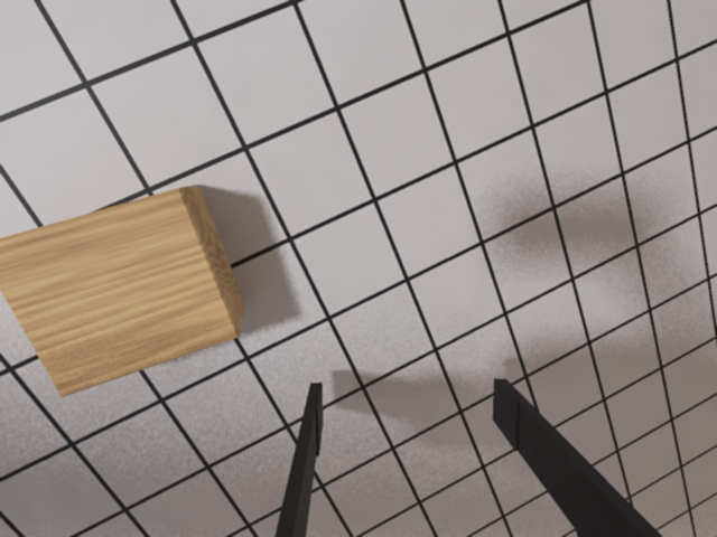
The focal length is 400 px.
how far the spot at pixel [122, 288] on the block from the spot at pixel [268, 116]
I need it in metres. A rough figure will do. 0.07 metres.
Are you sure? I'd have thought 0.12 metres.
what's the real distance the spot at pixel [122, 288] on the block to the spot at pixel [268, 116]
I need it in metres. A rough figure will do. 0.07 metres.
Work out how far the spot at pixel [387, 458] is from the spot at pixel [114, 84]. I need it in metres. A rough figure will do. 0.18 metres.
